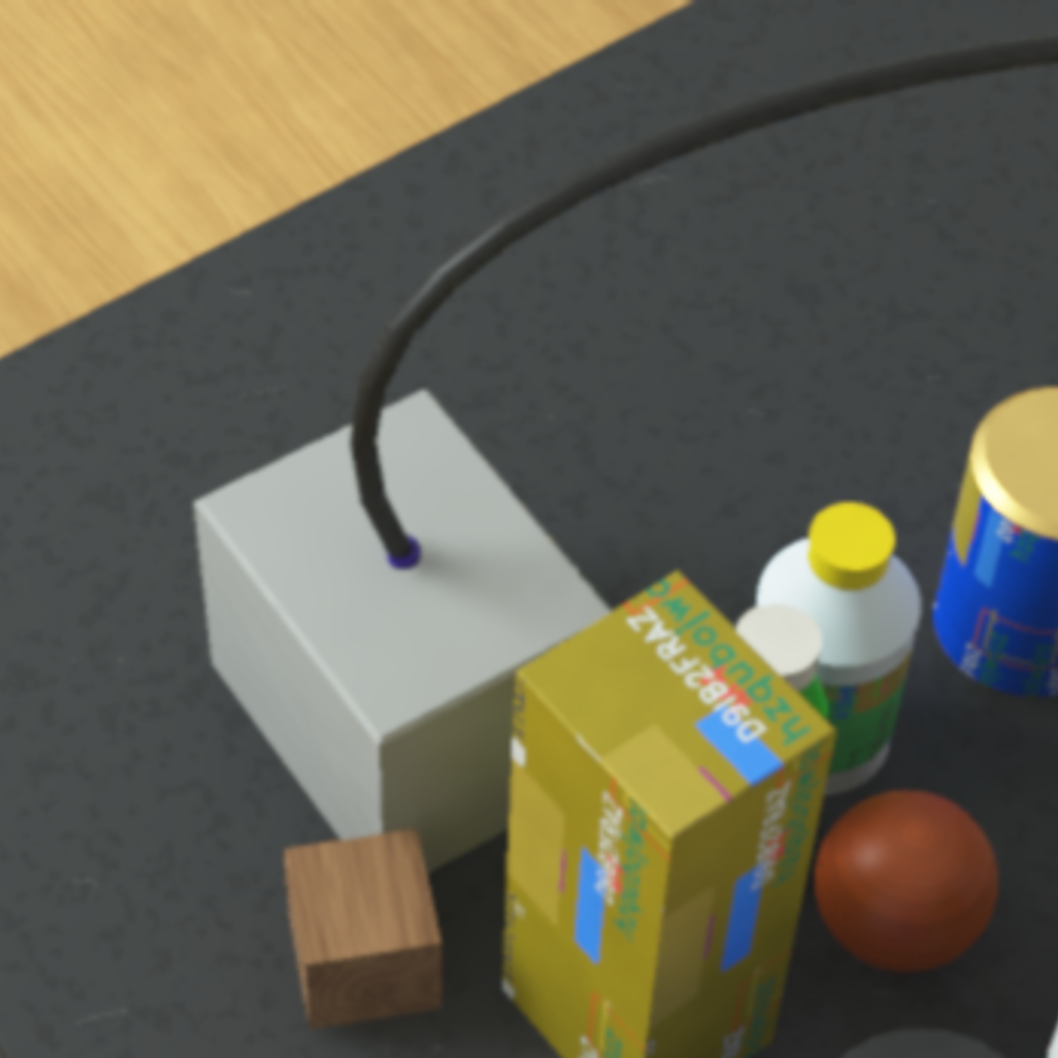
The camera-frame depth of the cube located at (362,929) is 103.8 centimetres.
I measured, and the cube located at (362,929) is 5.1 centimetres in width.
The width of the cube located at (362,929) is 5.1 centimetres.
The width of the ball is 6.4 centimetres.
